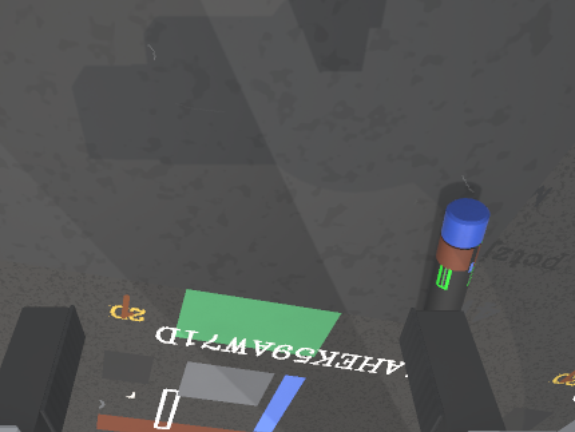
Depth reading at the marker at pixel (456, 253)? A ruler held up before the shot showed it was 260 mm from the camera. The range from the camera to the marker at pixel (456, 253) is 260 mm.
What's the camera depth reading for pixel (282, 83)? Relative to the camera, pixel (282, 83) sits at a depth of 215 mm.
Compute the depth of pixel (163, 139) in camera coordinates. Pixel (163, 139) sits 228 mm from the camera.
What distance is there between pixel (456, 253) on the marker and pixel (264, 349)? The direct distance between pixel (456, 253) on the marker and pixel (264, 349) works out to 140 mm.
